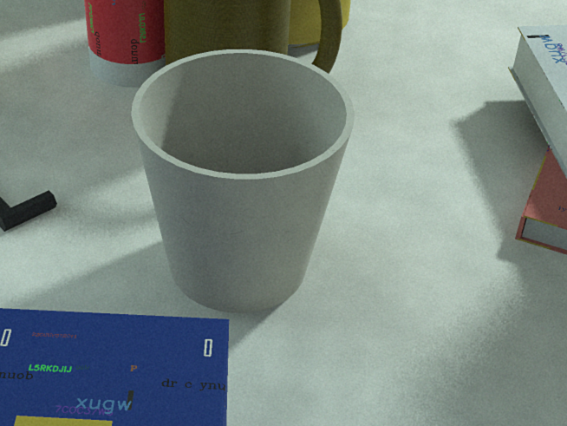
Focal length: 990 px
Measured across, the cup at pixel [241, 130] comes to 7.7 cm.
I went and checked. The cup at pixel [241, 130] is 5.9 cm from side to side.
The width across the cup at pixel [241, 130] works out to 5.9 cm.
